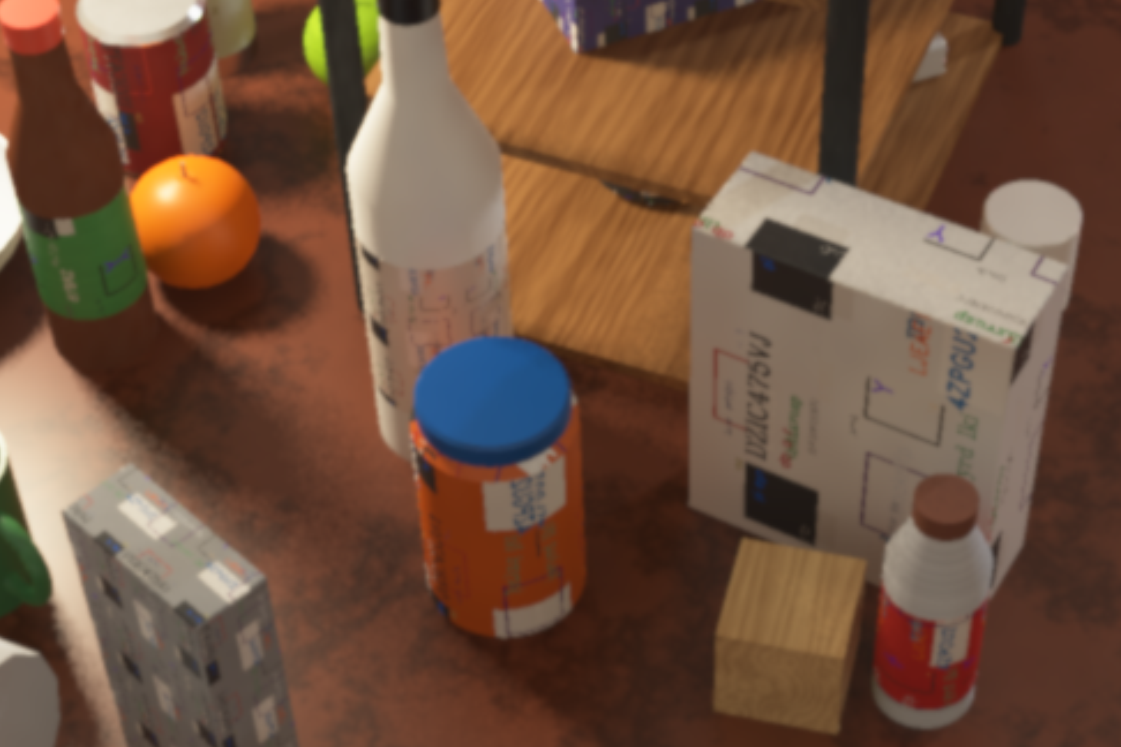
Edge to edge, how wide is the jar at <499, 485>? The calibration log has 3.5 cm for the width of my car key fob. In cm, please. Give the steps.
Depth ≈ 122.3 cm
Edges: (418, 489), (579, 483)
Apparent span = √((579 − 418)² + (489 − 483)²) = 161 px
Focal length ≈ 2550 px
Real span = depth × apparent span ÷ focal length = 122.3 × 161 ÷ 2550 = 7.7 cm
